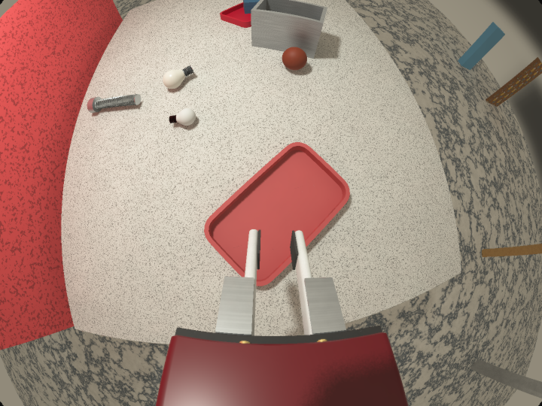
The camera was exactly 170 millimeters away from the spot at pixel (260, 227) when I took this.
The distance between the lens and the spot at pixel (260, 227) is 170 millimeters.
